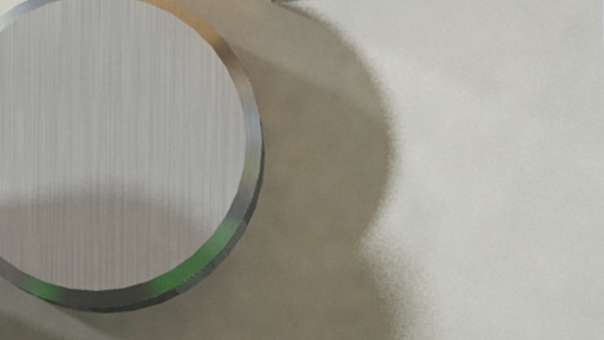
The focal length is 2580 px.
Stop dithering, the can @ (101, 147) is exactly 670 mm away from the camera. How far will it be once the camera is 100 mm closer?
570 mm

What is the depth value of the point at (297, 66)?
707 mm

